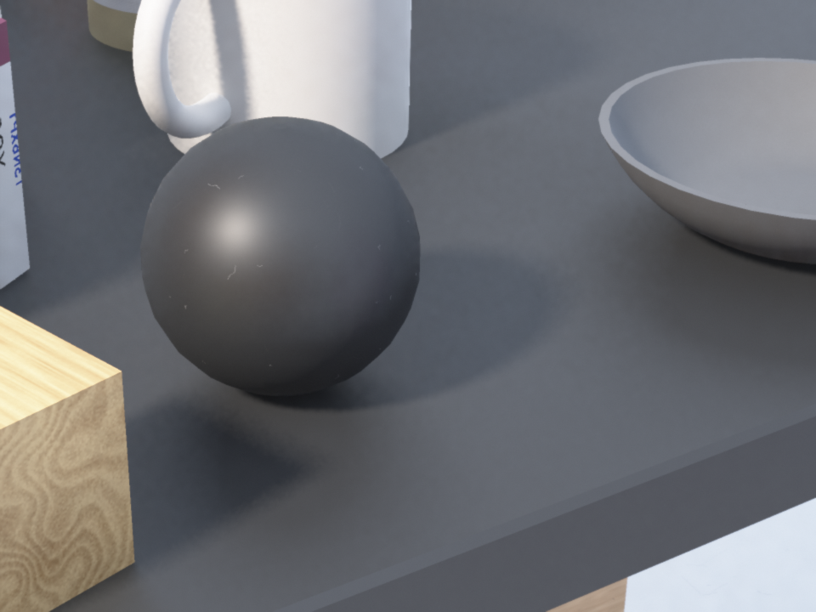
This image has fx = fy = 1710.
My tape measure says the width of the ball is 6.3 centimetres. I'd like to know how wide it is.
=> You said it's 6.3 centimetres.
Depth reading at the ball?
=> The camera is 36.9 centimetres from the ball.
